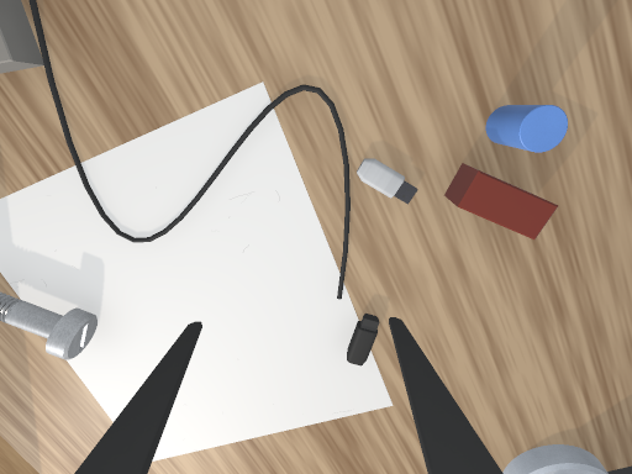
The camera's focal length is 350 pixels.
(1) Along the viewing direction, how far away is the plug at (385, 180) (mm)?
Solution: Around 230 millimeters.
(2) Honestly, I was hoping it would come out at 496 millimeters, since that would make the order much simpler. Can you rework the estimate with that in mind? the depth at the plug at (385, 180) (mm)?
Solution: Roughly 230 millimeters from the viewpoint.
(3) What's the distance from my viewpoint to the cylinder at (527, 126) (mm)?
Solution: Depth: 178 millimeters.
